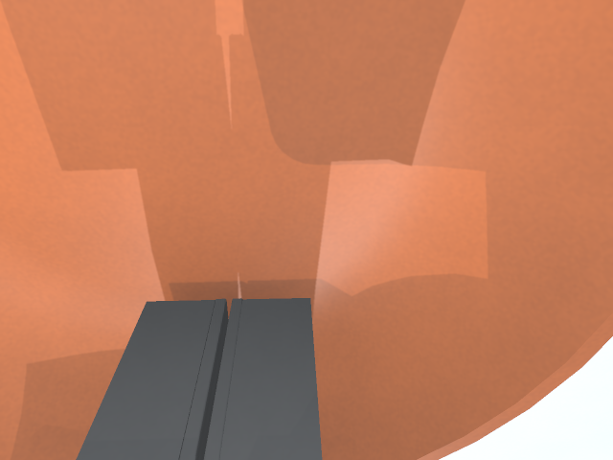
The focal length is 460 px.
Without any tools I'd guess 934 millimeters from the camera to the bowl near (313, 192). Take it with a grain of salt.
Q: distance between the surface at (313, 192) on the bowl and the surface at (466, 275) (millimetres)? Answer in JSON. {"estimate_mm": 27}
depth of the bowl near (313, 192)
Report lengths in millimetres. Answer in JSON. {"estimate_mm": 68}
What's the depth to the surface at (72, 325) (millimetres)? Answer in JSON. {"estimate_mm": 81}
